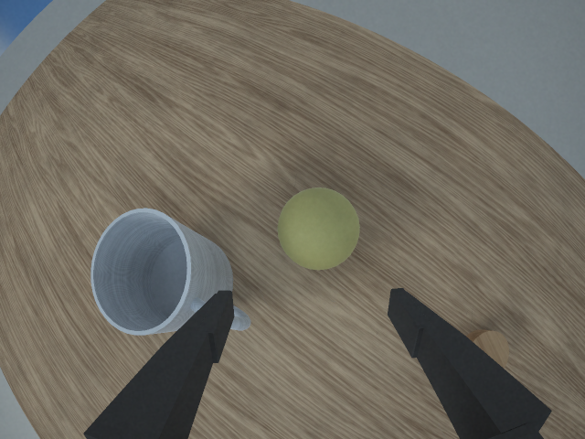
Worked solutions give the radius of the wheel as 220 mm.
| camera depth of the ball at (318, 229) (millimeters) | 206 |
